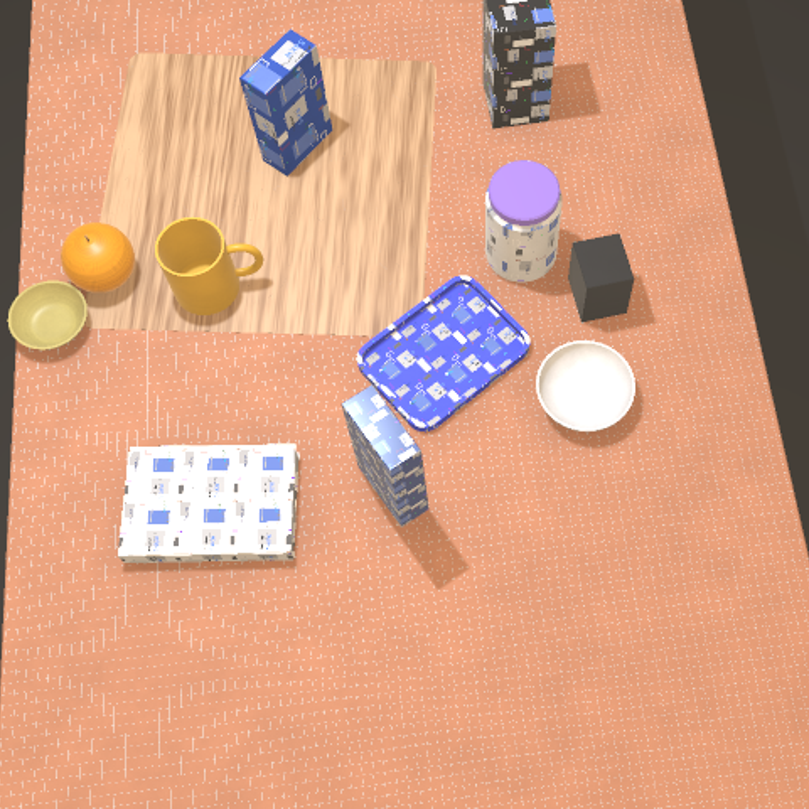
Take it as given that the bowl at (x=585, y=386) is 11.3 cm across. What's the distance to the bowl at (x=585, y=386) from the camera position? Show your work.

Physical span = 11.3 cm (your figure)
Opposite edges: (536, 385), (634, 385)
Apparent span = 634 - 536 = 98 px
Focal length ~ 1200 px
Depth = focal length * physical span / apparent span = 1200 * 11.3 / 98 = 138.4 cm
